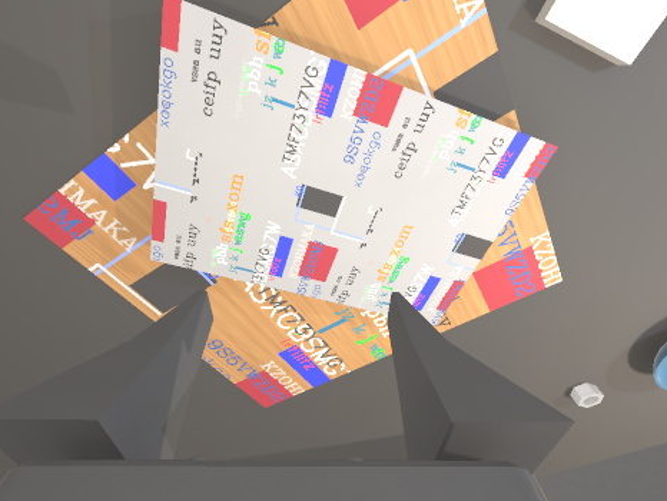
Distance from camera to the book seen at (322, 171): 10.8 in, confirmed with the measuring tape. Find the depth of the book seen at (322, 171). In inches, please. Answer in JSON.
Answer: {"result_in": 10.8}
